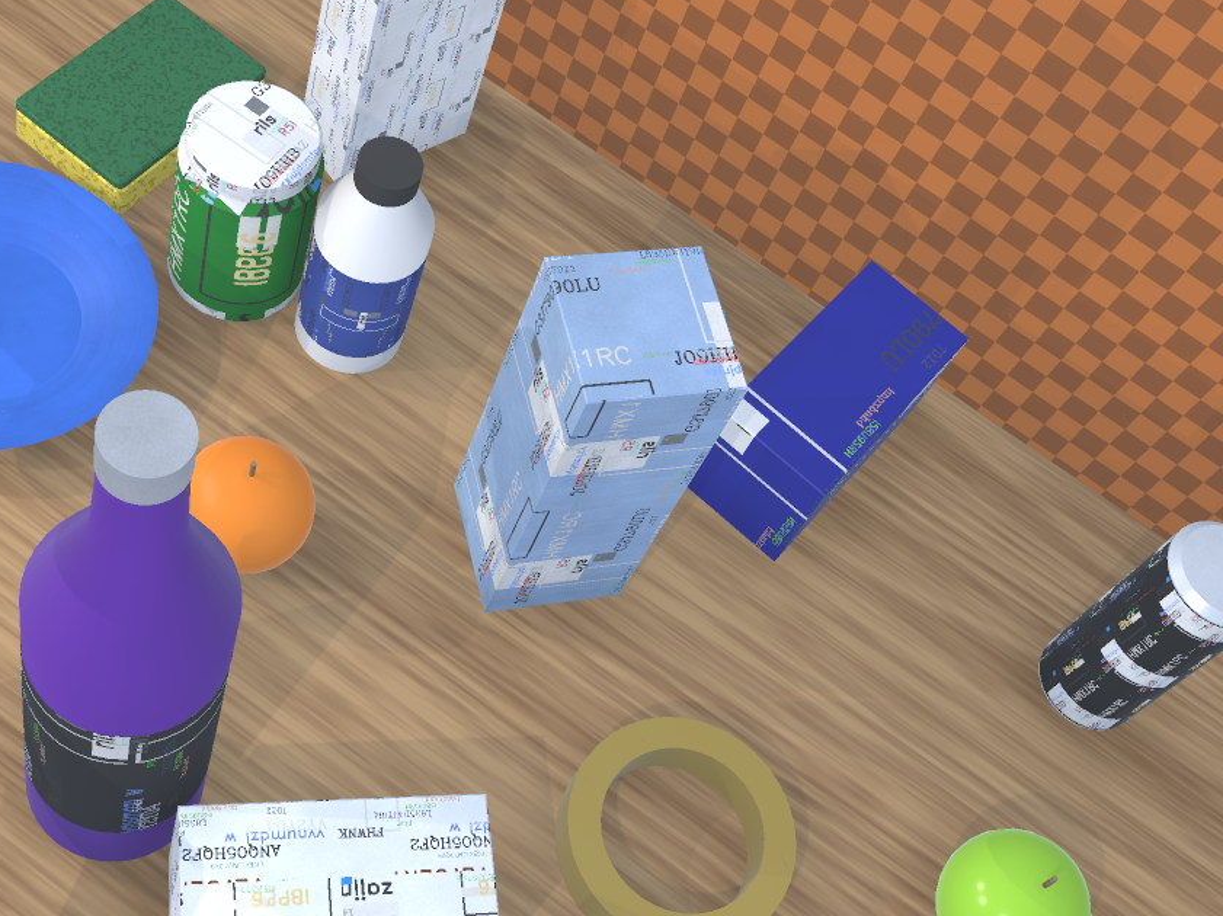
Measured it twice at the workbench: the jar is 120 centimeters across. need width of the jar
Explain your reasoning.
120 centimeters can't be right, so I'll go by the picture.
Distance ≈ 85.1 cm
Endpoints: (174, 187), (313, 215)
Span in pixels = √((313 − 174)² + (215 − 187)²) = 142 px
Focal length ≈ 1820 px
Actual span = distance × span in pixels / focal length = 85.1 × 142 / 1820 = 6.6 cm
